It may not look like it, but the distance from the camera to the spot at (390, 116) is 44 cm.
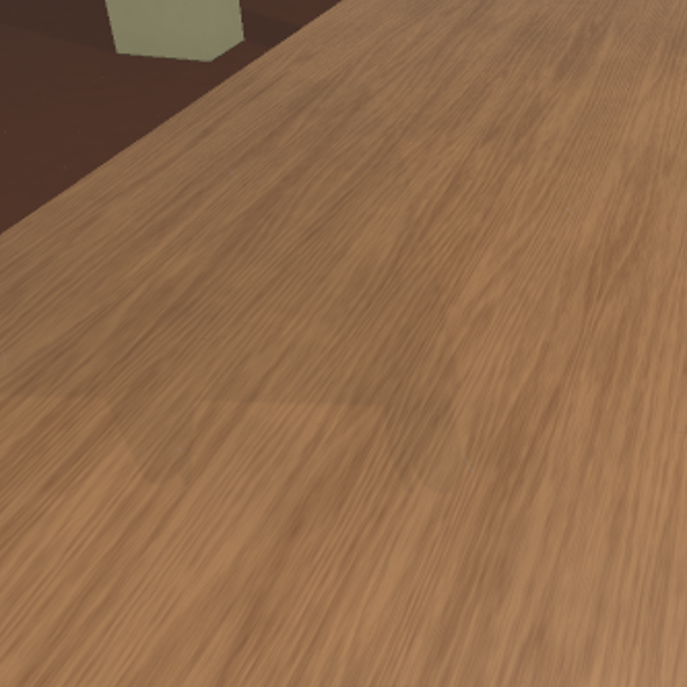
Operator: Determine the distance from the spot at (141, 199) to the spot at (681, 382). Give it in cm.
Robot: 23
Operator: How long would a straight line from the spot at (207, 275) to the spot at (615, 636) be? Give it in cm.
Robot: 20
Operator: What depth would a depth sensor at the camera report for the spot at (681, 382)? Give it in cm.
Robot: 25
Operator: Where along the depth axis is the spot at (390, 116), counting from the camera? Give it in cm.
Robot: 44
